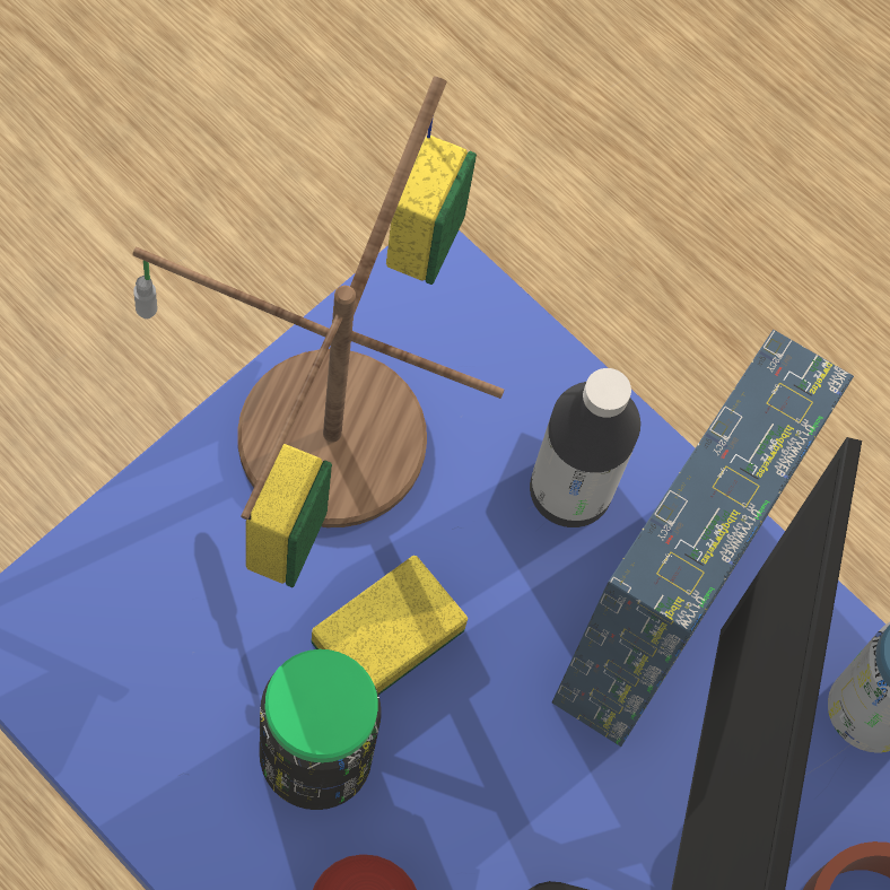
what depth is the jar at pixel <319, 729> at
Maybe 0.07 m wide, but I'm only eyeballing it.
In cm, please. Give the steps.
Real size: about 7.6 cm
Endpoints: (260, 729), (377, 729)
Apparent size = 377 - 260 = 117 px
Focal length: about 2230 px
Depth = focal length * real size / apparent size = 2230 * 7.6 / 117 = 144.9 cm
